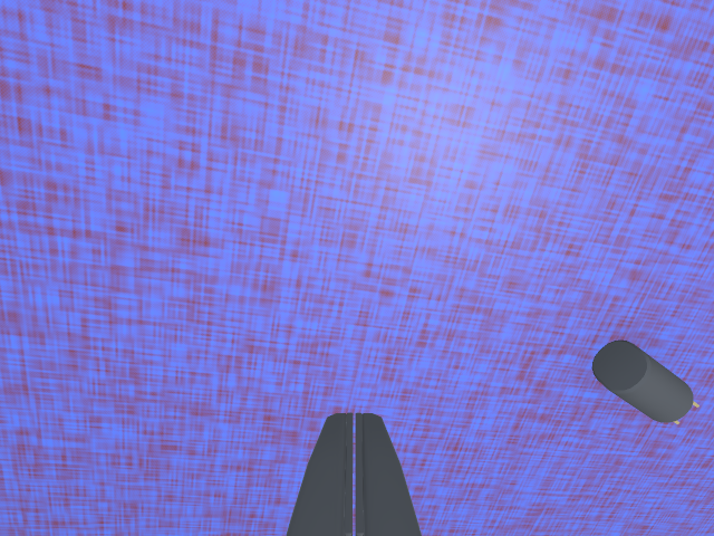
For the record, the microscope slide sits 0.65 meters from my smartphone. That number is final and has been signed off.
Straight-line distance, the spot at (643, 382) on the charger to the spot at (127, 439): 0.241 meters.
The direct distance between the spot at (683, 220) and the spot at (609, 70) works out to 0.079 meters.
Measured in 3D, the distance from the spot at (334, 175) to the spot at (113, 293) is 0.103 meters.
